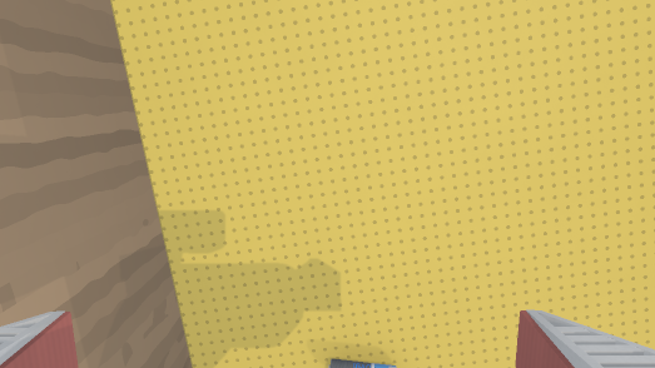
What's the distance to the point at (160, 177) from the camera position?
12.6 inches.

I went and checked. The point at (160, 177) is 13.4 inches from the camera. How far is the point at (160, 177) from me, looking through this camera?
13.4 inches.

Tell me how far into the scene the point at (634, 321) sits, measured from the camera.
13.5 inches.

